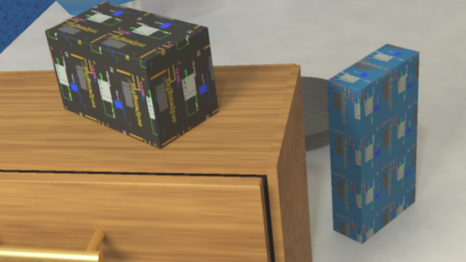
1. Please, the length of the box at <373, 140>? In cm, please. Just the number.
19.2
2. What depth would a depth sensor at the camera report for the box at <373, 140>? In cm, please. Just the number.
73.6
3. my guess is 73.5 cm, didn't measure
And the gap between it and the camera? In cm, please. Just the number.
73.6
